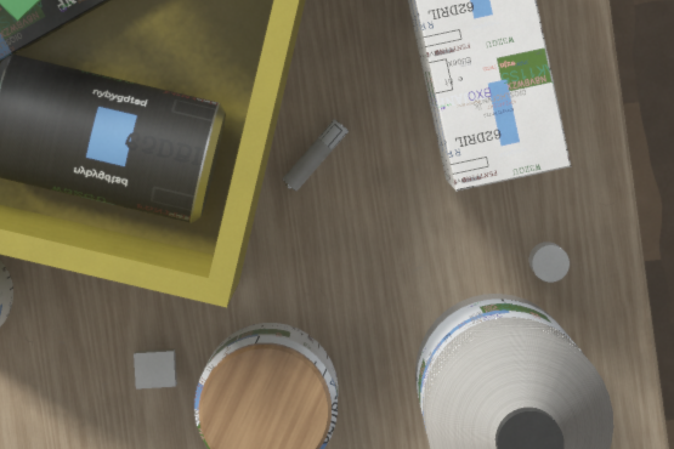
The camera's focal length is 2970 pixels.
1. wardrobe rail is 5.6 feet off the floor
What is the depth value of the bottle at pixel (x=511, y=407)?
The bottle at pixel (x=511, y=407) sits 4.4 feet from the camera.
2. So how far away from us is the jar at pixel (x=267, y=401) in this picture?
The jar at pixel (x=267, y=401) has a depth from the camera of 5 feet.
